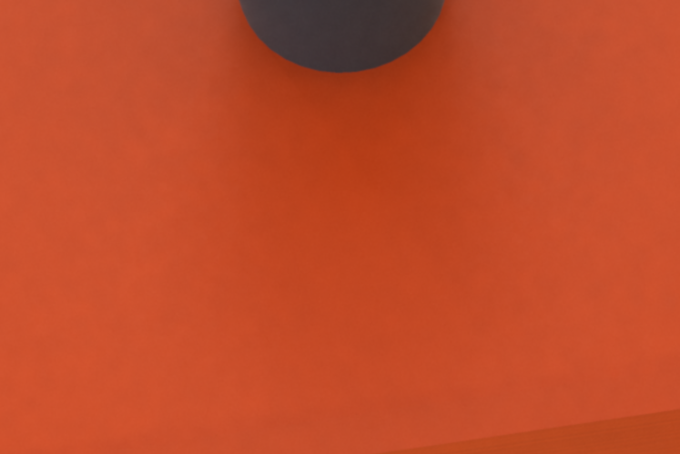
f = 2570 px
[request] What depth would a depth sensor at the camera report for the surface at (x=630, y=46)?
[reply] 24.2 inches
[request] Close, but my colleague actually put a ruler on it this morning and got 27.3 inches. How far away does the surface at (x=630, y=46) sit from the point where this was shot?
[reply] 27.3 inches
